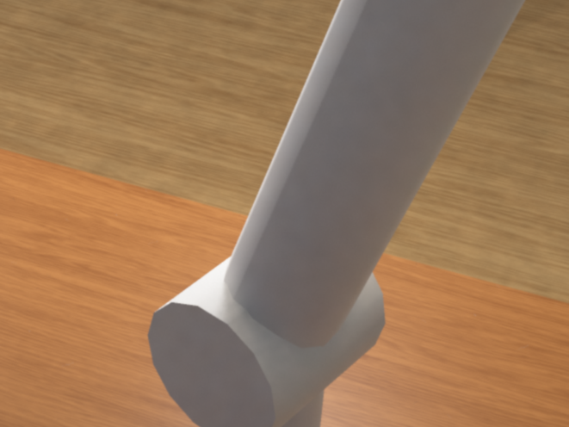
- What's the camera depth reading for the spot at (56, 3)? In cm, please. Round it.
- 315 centimetres
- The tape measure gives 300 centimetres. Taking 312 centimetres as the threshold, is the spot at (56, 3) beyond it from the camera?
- no
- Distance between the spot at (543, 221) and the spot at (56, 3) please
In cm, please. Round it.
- 118 centimetres
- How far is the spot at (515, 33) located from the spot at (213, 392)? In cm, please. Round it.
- 236 centimetres
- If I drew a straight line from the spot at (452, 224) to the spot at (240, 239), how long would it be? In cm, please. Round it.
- 177 centimetres
